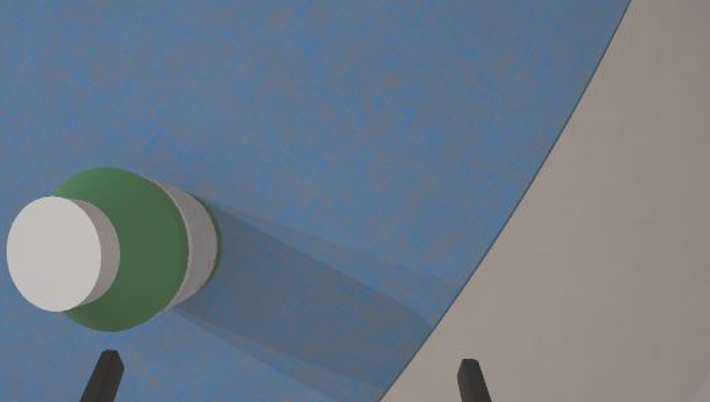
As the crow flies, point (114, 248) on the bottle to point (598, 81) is 108.7 cm.
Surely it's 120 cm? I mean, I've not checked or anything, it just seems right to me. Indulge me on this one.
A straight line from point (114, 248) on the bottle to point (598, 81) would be 108.7 cm long.
